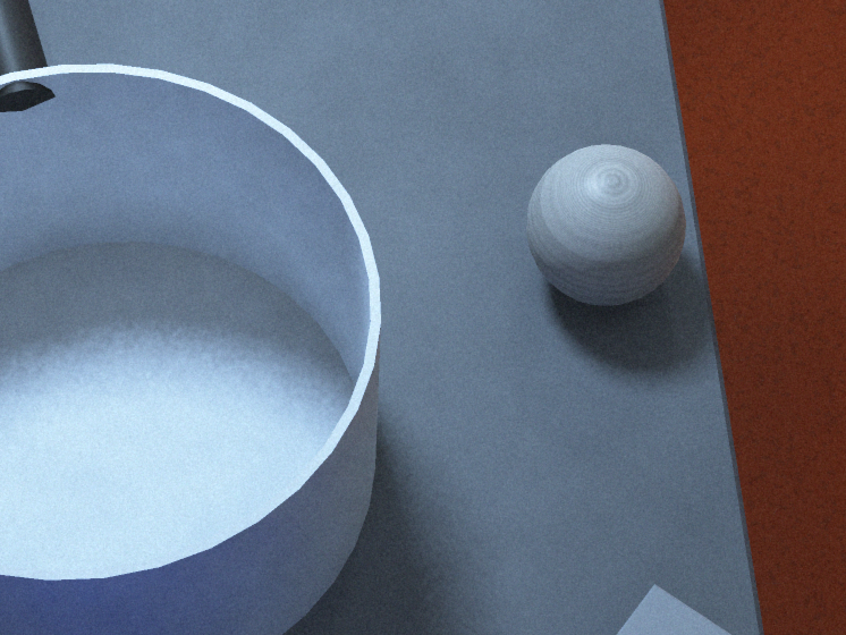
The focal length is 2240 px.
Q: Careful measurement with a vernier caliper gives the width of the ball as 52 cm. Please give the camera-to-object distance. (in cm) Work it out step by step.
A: 52 cm can't be right, so I'll go by the picture.
Physical span ≈ 5.2 cm
Endpoints: (535, 260), (677, 189)
Span in pixels = √((677 − 535)² + (260 − 189)²) = 159 px
Distance from the camera = focal length × physical span ÷ span in pixels = 2240 × 5.2 ÷ 159 = 73.3 cm
